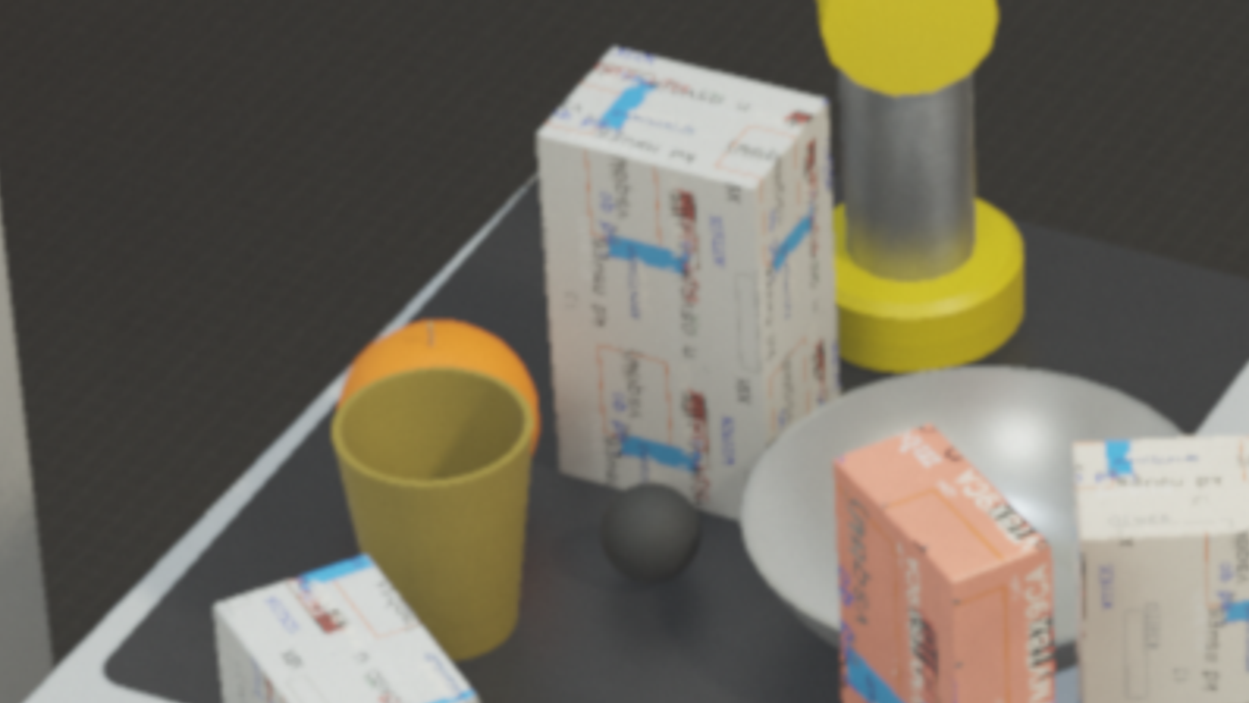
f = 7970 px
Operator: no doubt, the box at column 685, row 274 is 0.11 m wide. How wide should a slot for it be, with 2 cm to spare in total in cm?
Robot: 13
